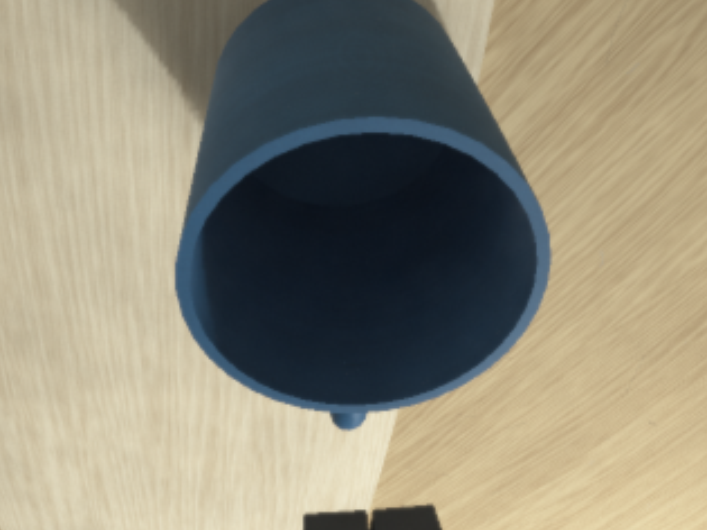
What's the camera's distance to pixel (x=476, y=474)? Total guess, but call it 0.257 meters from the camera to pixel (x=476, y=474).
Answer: The z-distance from the camera to pixel (x=476, y=474) is 0.349 meters.
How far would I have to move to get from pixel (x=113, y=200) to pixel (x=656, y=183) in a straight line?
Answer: The direct distance between pixel (x=113, y=200) and pixel (x=656, y=183) works out to 0.192 meters.
